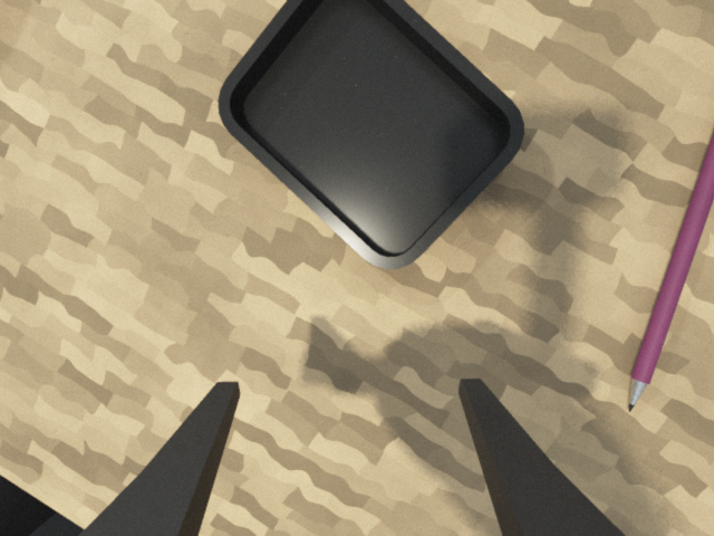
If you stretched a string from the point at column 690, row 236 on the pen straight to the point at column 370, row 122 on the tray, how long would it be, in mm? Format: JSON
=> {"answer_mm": 141}
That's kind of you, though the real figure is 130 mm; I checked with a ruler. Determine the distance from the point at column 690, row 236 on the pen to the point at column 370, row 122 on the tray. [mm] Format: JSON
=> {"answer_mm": 130}
